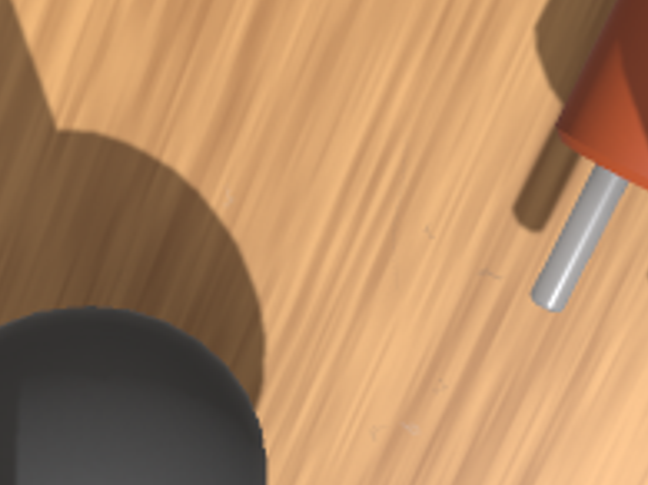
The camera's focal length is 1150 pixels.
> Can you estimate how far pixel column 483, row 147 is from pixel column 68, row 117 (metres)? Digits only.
0.051
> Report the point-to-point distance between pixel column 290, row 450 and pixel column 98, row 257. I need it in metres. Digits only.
0.034
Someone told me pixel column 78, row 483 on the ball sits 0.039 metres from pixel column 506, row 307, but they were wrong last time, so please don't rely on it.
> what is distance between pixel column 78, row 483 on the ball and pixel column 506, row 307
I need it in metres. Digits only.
0.056
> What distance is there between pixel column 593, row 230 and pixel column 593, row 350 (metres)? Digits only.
0.023
